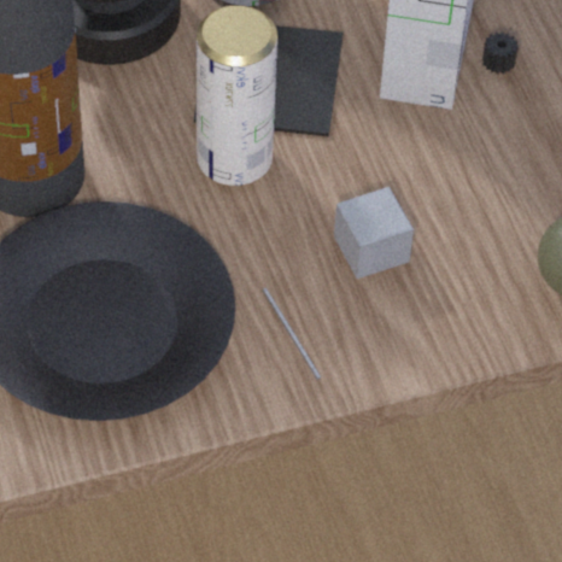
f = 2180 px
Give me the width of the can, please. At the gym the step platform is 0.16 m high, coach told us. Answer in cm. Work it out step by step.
Depth ~ 145.7 cm
Endpoints: (197, 95), (274, 95)
Apparent size = 274 - 197 = 77 px
Physical size = depth * apparent size / focal length = 145.7 * 77 / 2180 = 5.1 cm
